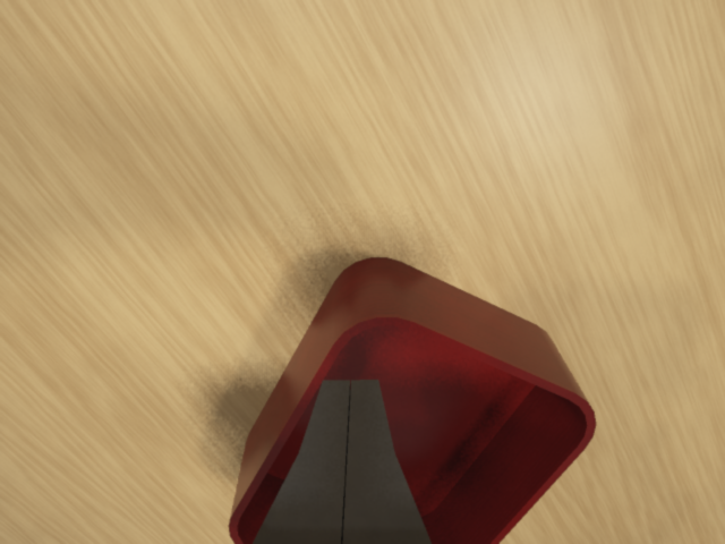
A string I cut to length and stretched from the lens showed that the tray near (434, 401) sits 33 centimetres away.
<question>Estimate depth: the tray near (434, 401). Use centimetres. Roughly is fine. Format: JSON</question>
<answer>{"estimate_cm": 33}</answer>
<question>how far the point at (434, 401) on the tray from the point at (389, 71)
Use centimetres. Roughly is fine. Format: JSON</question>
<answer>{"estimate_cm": 18}</answer>
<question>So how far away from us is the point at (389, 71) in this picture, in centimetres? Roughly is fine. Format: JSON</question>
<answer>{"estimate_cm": 25}</answer>
